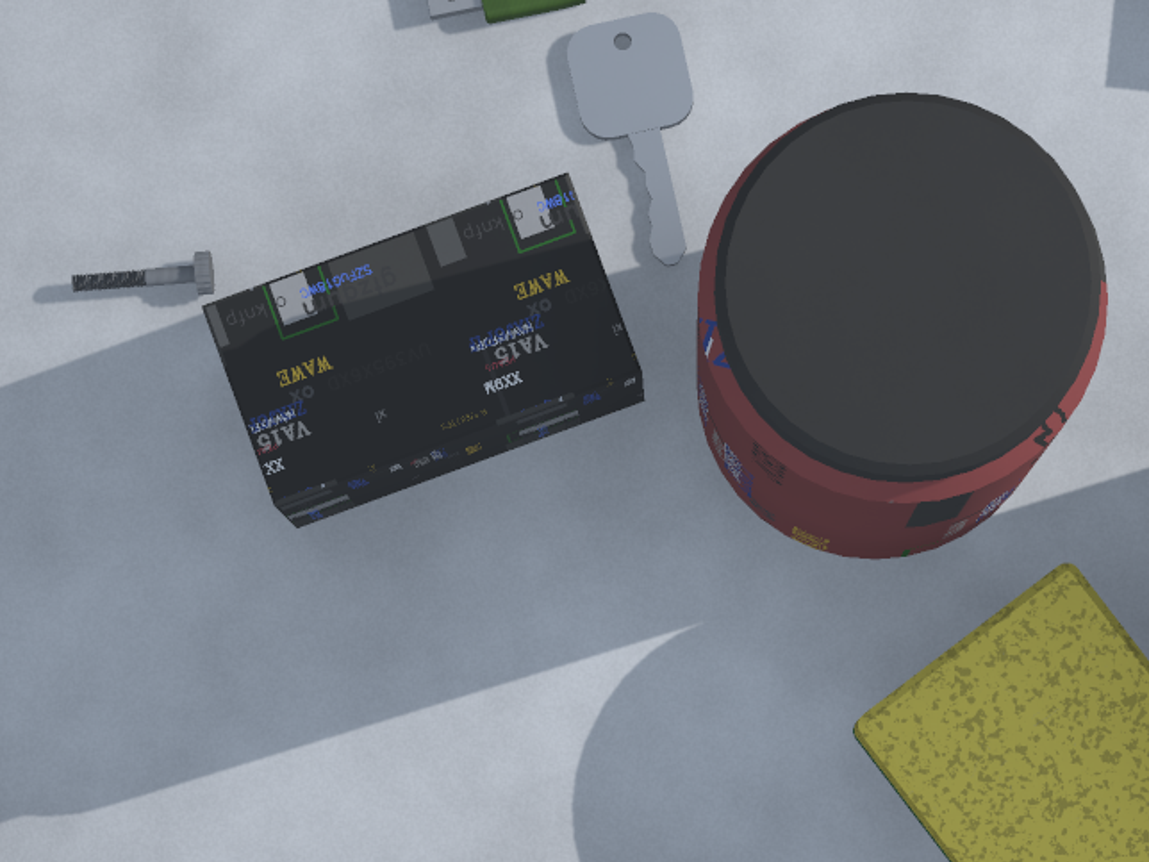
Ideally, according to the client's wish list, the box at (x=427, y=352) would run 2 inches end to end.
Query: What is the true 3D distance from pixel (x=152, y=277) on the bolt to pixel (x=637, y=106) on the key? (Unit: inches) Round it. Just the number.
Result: 4
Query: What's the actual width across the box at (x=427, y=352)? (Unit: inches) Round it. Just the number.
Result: 2
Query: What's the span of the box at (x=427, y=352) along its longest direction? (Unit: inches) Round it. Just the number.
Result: 3
